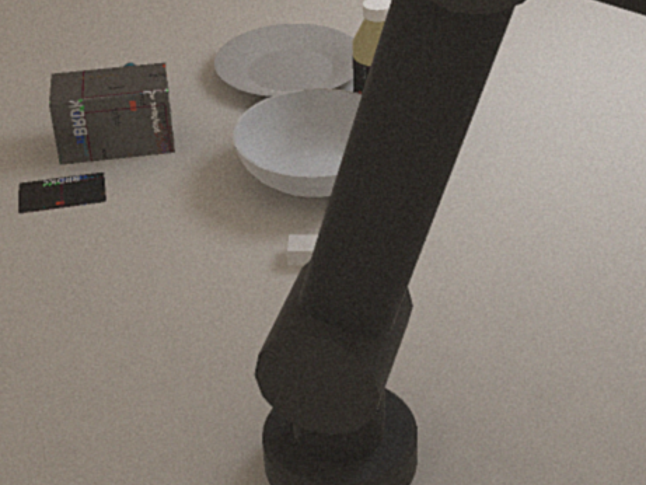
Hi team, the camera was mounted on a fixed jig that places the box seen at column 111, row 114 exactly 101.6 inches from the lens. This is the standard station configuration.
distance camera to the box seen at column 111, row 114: 101.6 inches
